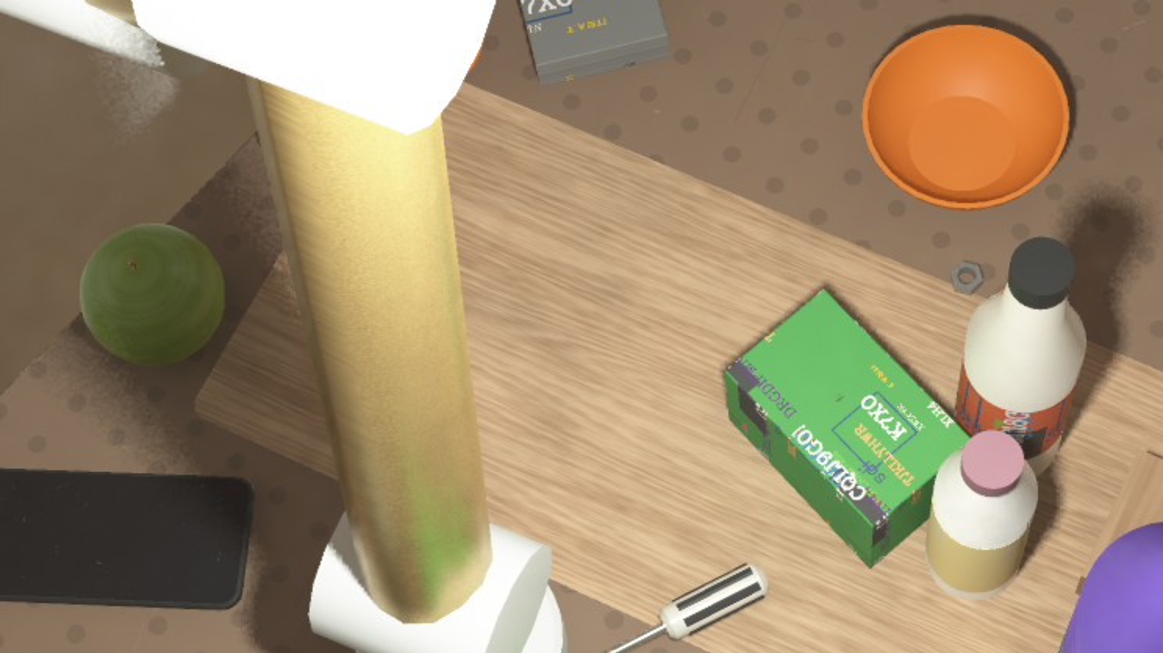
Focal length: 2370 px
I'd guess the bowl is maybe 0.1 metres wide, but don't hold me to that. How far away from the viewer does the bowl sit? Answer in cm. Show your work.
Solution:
Physical span: about 11.6 cm
Edges: (863, 117), (1068, 117)
Span in the image = 1068 - 863 = 205 px
Distance = focal length * physical span / span in the image = 2370 * 11.6 / 205 = 134.1 cm
